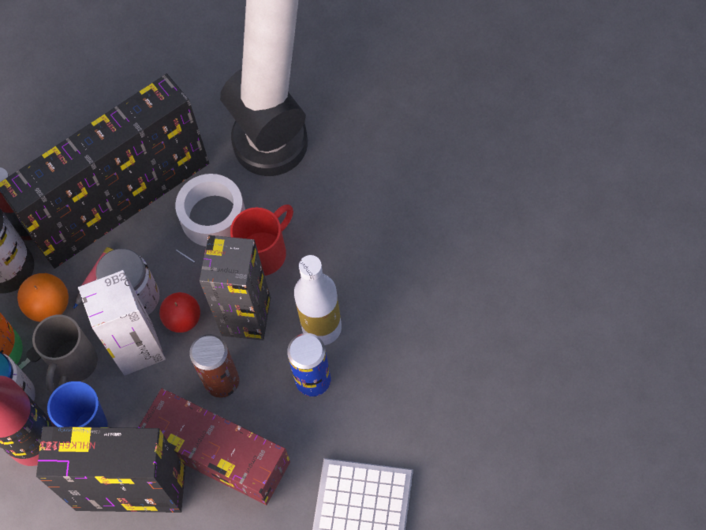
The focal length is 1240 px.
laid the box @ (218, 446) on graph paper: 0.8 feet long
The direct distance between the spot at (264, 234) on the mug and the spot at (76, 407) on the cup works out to 1.5 feet.
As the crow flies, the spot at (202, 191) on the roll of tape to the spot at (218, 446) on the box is 1.6 feet.
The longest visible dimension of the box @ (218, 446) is 0.8 feet.
